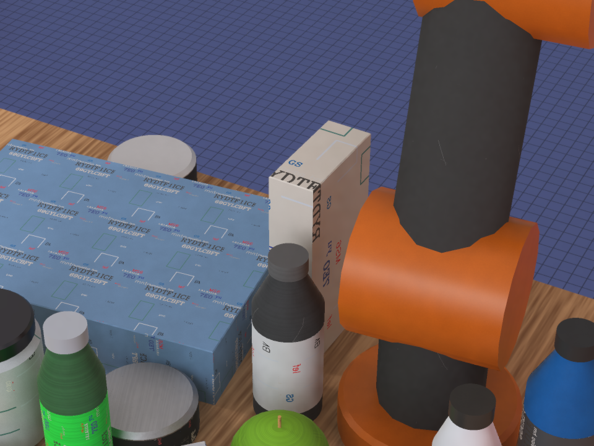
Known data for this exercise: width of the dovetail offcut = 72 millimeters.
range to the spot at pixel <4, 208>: 1217 millimeters
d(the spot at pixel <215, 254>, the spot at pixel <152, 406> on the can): 165 millimeters
